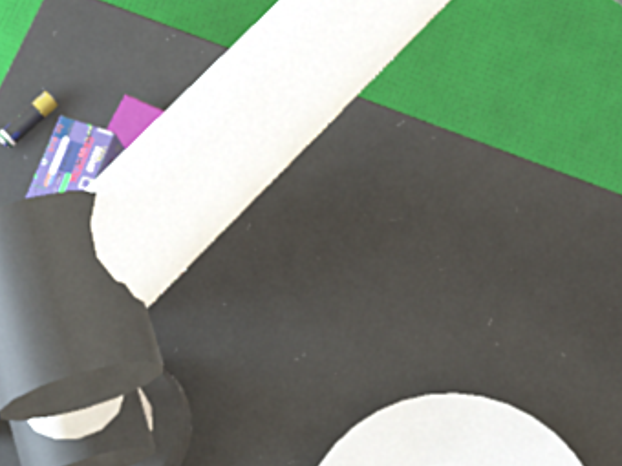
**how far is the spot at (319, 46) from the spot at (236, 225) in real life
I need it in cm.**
About 37.5 cm

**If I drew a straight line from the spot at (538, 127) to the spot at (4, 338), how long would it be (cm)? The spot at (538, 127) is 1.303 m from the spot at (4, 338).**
130.3 cm

